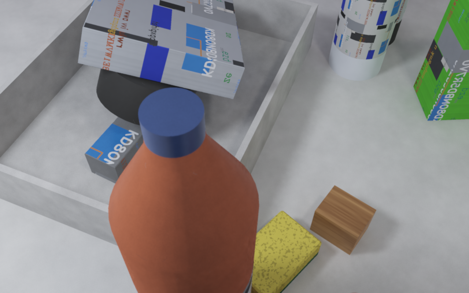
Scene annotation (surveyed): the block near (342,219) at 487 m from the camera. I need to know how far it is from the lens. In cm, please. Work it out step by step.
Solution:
487 m can't be right, so I'll go by the picture.
True size ≈ 5.3 cm
Opposite edges: (319, 204), (364, 233)
Apparent size = sqrt((364 - 319)^2 + (233 - 204)^2) = 54 px
Focal length ≈ 470 px
Distance from the camera = focal length * true size / apparent size = 470 * 5.3 / 54 = 46.1 cm
